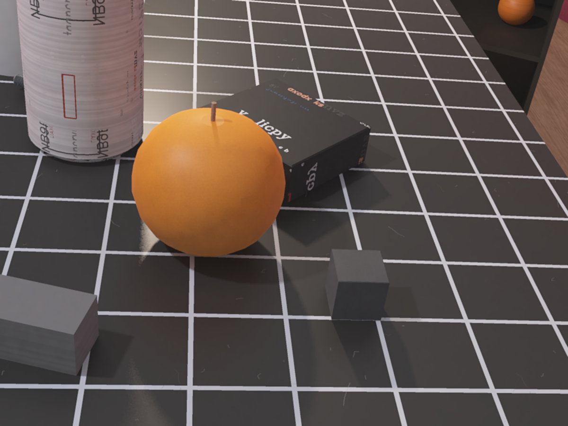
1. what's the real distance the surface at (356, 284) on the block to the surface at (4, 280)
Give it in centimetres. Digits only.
16.8
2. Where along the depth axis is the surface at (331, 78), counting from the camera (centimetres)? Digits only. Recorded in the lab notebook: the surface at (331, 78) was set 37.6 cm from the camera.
37.6
